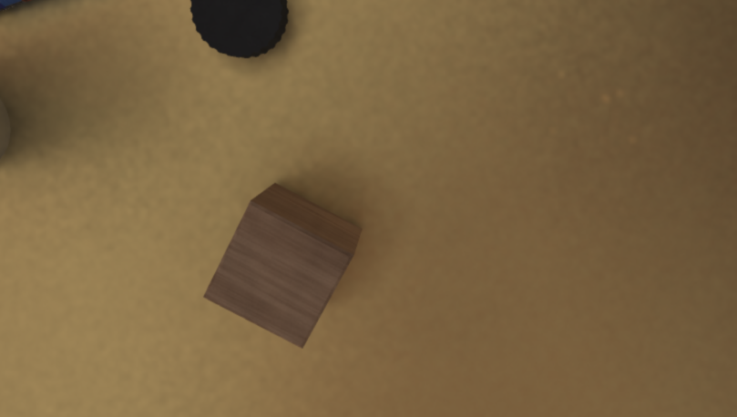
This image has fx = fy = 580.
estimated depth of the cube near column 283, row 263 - 24.3 cm
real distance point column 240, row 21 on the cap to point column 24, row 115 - 12.2 cm
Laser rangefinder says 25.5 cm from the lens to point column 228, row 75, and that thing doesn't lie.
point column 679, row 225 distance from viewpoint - 25.6 cm
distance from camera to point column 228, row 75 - 25.5 cm
